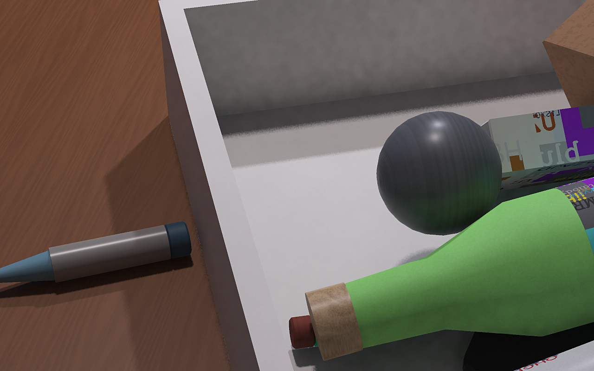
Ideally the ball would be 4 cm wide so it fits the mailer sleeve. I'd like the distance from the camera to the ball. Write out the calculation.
Actual size ≈ 5.6 cm
Edges: (387, 208), (489, 136)
Size in pixels = √((489 - 387)² + (208 - 136)²) = 125 px
Focal length ≈ 1170 px
Distance from the camera = focal length × actual size / size in pixels = 1170 × 5.6 / 125 = 52.4 cm
